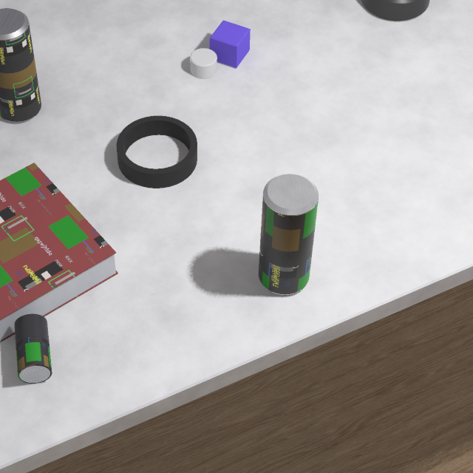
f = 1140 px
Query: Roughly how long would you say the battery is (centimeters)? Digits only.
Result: 6.9
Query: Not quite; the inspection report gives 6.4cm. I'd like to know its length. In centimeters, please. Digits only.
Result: 6.4
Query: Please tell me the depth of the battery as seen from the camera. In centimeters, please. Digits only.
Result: 102.6
